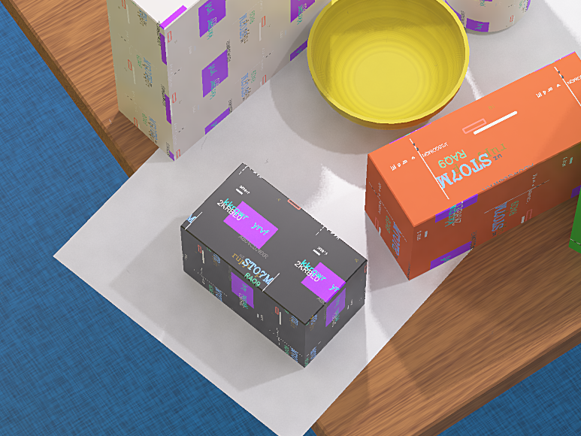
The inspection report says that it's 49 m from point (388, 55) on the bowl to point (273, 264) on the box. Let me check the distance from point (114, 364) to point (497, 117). Looks like 1.09 m.
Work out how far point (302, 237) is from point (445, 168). About 0.11 m, straight-line.
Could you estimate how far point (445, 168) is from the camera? I'd estimate 2.05 m.
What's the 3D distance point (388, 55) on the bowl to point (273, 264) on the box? Roughly 0.24 m. The 49 m figure must have the wrong number or unit.
